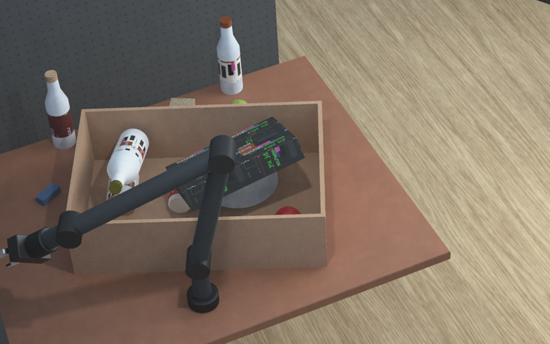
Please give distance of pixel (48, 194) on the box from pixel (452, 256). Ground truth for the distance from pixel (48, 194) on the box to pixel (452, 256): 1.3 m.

1.3 m

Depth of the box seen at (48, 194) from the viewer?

3.41 m

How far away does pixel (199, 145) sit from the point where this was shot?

3.48 m

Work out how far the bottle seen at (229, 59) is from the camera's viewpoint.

3.59 m

